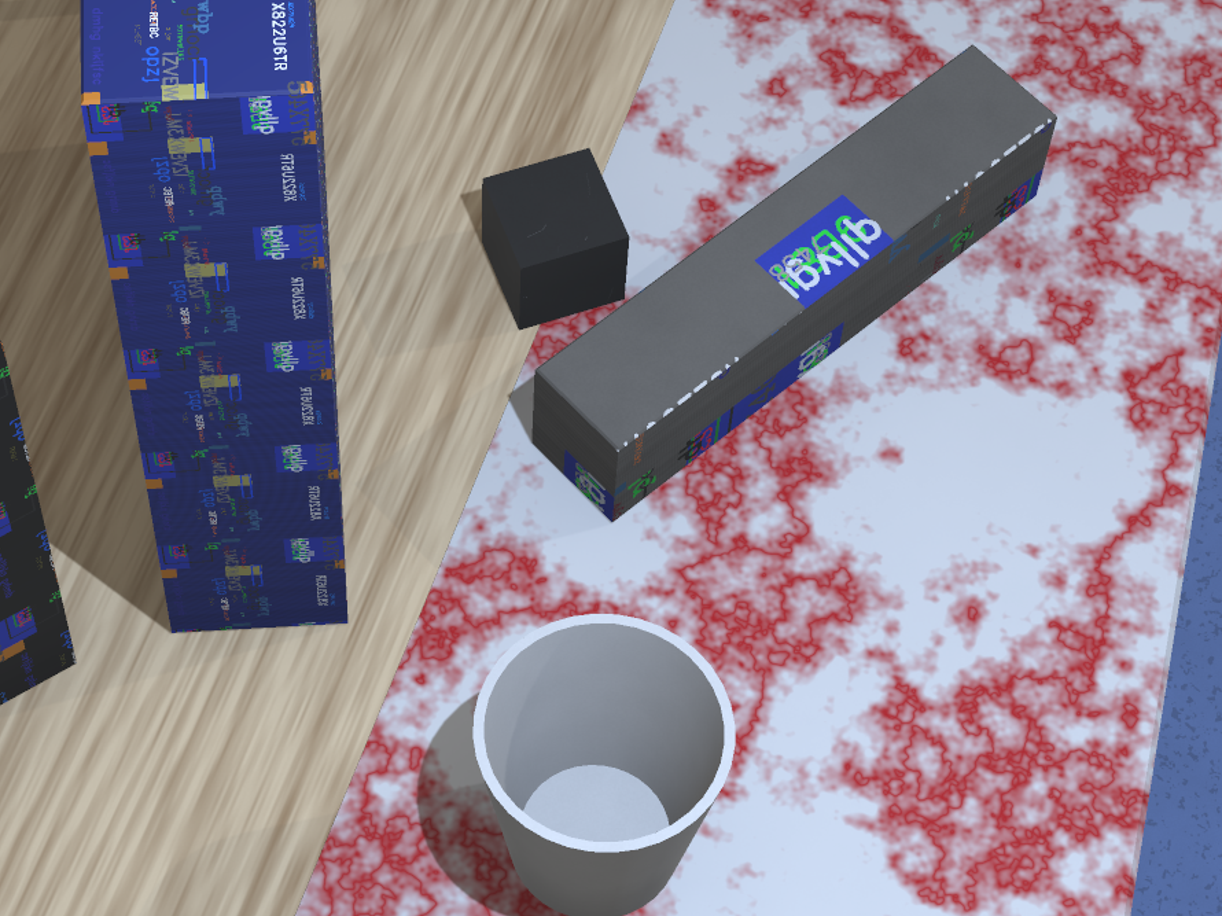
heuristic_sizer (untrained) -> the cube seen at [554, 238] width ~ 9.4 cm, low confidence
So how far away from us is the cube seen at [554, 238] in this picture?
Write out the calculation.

True span: about 4.6 cm
Edges: (489, 257), (621, 218)
Span in the image = sqrt((621 - 489)^2 + (257 - 218)^2) = 138 px
Focal length: about 3230 px
Depth = focal length * true span / span in the image = 3230 * 4.6 / 138 = 107.7 cm
